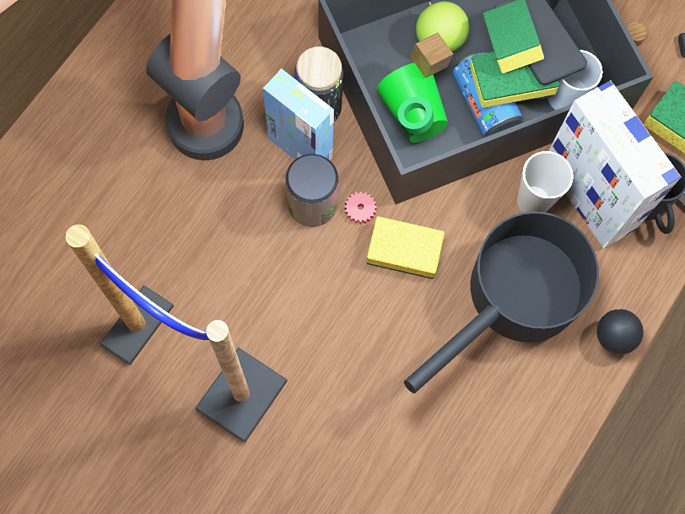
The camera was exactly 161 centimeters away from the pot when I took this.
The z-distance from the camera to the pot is 161 centimeters.
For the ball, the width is 6 centimeters.
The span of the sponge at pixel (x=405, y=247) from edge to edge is 10 centimeters.
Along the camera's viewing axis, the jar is 155 centimeters out.
